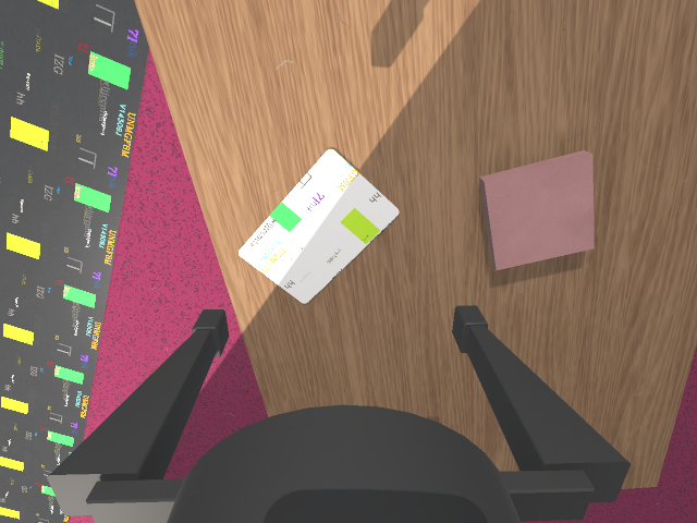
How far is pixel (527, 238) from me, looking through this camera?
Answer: around 9.1 inches
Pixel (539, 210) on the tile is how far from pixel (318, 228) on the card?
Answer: around 4.8 inches
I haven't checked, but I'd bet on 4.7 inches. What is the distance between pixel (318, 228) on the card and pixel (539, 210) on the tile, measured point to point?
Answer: around 4.8 inches
